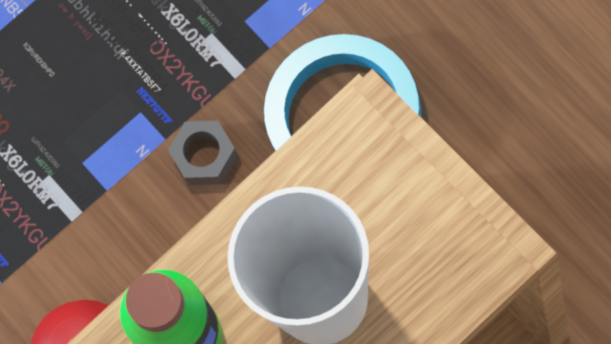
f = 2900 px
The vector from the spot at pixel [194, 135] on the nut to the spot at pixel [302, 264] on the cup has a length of 0.31 m.
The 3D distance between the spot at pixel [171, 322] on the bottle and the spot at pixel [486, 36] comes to 0.47 m.
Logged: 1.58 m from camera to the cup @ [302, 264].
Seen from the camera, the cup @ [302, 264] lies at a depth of 1.58 m.
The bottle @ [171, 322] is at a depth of 1.49 m.
